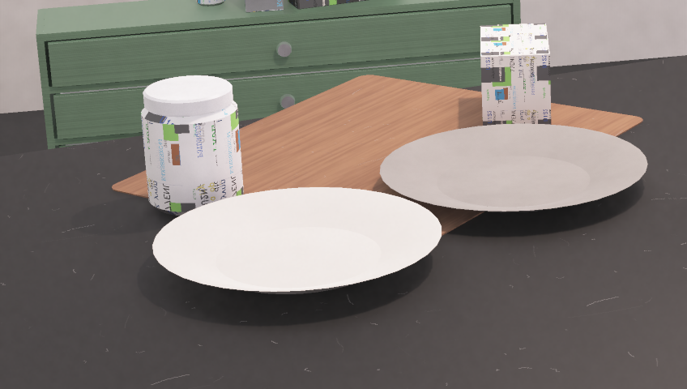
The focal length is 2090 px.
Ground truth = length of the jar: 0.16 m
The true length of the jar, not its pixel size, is 0.16 m.
